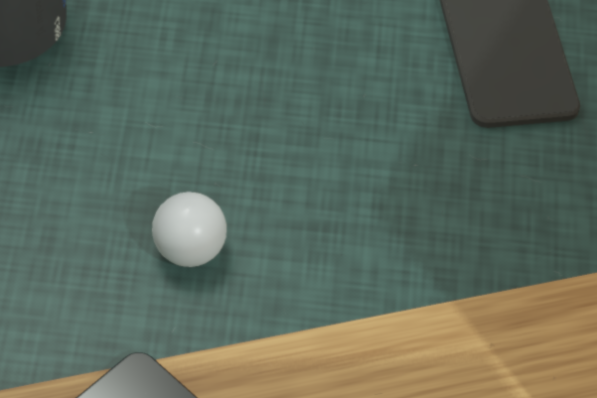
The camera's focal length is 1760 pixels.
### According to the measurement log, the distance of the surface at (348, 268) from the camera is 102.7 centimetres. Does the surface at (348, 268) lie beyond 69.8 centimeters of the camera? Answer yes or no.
yes

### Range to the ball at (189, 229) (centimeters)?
99 centimeters

